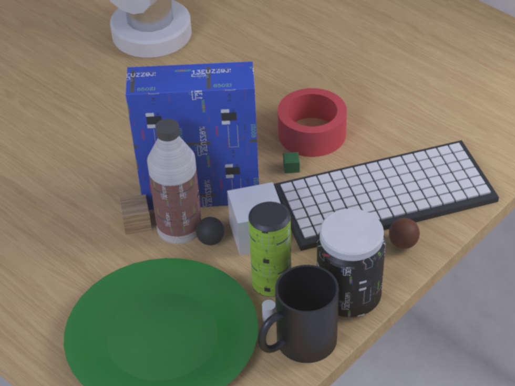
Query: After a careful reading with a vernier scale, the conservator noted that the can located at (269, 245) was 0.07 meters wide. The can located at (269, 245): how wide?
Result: 0.07 meters
